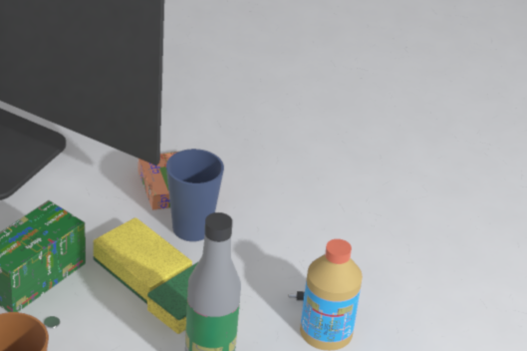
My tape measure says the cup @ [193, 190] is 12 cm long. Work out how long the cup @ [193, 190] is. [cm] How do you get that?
Real span ≈ 12.0 cm (from the question)
No estimate is needed, so the answer is 12.0 cm.
